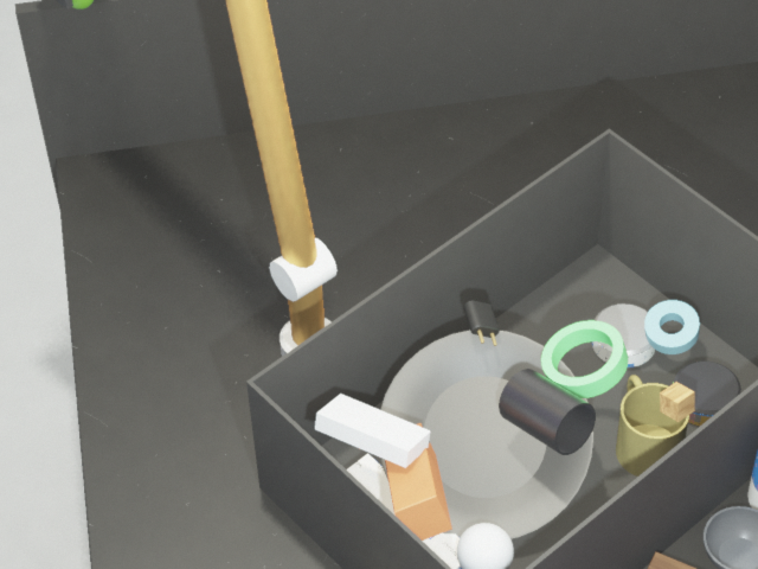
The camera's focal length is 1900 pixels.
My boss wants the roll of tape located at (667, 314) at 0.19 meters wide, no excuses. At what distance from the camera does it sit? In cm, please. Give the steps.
True size ≈ 6.6 cm
Edges: (646, 329), (698, 324)
Apparent size = √((698 − 646)² + (329 − 324)²) = 52 px
Depth = focal length × true size ÷ apparent size = 1900 × 6.6 ÷ 52 = 241.2 cm
